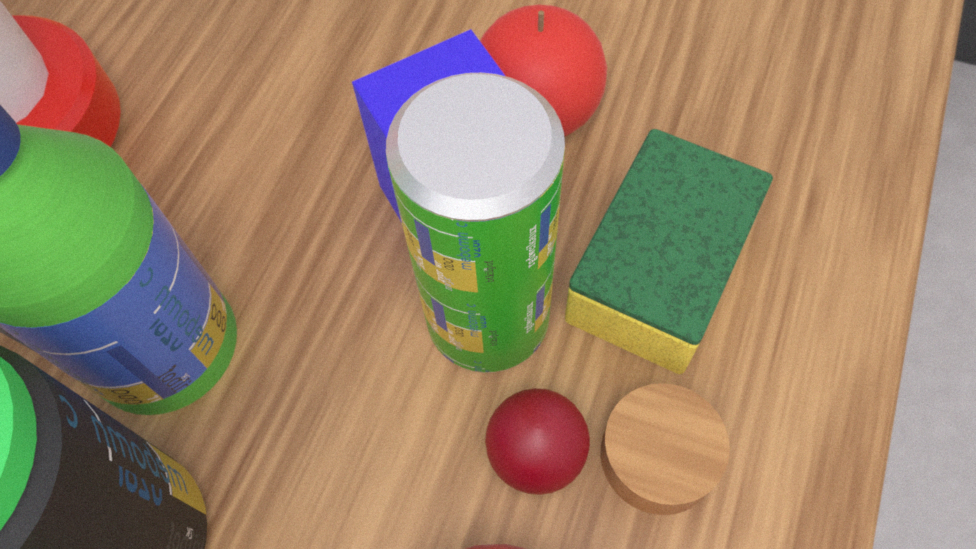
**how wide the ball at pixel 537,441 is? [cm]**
3.8

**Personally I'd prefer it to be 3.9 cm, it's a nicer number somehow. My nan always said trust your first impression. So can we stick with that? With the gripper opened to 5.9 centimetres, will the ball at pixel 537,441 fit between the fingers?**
yep

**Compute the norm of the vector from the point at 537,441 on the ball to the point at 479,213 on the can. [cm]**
10.2

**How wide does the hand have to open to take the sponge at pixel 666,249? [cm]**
5.5

